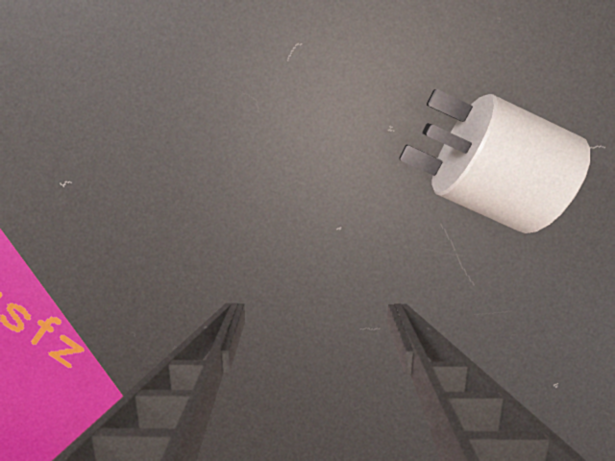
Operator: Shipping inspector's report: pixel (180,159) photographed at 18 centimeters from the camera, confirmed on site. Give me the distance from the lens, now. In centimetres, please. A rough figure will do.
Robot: 18 centimeters
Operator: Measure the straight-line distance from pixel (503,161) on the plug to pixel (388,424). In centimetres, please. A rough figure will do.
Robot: 15 centimeters
